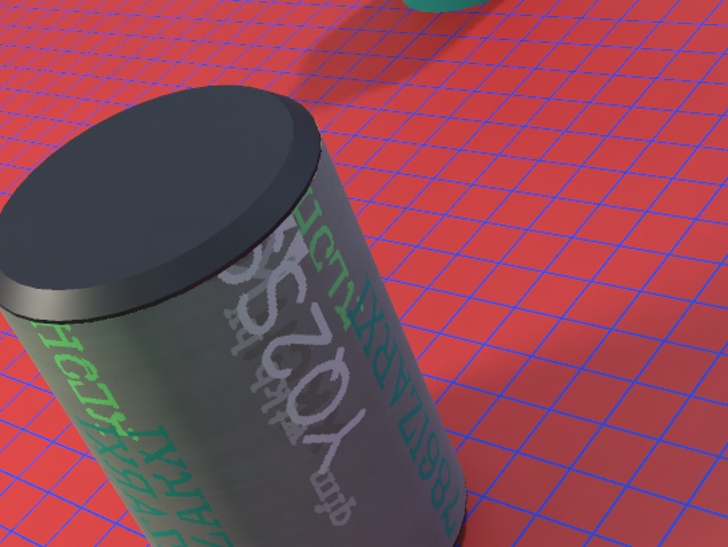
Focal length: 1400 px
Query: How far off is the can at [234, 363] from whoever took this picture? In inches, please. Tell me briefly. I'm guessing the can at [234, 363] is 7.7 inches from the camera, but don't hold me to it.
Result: 10.4 inches.
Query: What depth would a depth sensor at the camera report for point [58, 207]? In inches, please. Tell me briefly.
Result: 11.1 inches or so.
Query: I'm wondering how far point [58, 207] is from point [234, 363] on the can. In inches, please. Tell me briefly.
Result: 2 inches or so.
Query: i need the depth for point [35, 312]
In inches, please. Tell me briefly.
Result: 10.3 inches.
